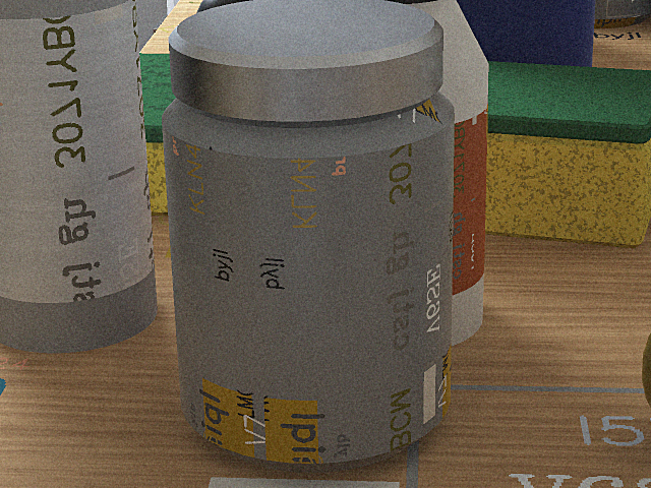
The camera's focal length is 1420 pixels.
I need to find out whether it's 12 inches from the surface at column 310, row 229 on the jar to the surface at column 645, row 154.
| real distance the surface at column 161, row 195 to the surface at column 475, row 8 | 5.1 inches. |
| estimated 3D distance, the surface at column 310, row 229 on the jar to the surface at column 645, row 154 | 6.7 inches. |
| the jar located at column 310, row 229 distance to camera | 11.6 inches. |
